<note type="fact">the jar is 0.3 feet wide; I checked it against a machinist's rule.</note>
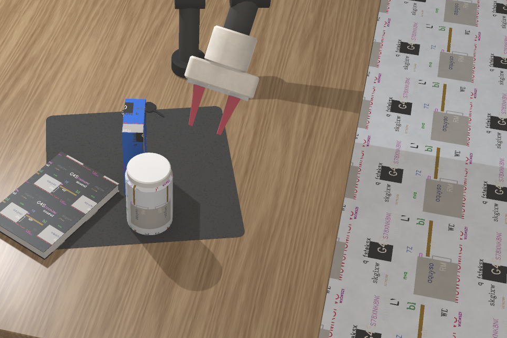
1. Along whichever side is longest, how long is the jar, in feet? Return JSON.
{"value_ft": 0.6}
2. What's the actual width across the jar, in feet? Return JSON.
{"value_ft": 0.3}
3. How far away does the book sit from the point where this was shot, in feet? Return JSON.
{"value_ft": 6.9}
